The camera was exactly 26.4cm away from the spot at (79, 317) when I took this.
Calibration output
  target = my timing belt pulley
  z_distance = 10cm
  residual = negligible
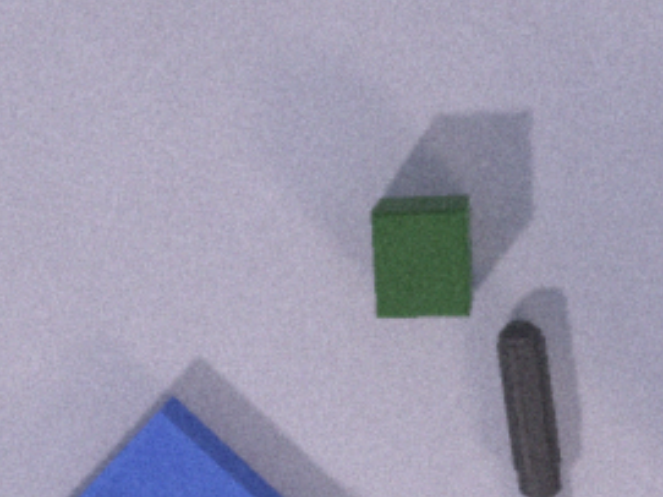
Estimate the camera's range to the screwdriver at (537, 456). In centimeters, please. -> 24.5
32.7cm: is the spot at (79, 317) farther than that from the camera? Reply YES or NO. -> NO.
